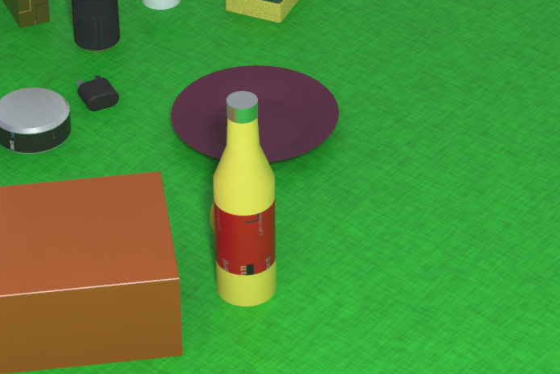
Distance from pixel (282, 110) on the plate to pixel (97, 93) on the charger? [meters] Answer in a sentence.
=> The 3D distance between pixel (97, 93) on the charger and pixel (282, 110) on the plate comes to 0.21 m.
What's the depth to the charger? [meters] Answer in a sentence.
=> The depth of the charger is 2.66 m.
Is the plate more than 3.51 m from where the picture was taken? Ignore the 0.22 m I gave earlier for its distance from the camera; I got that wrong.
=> no
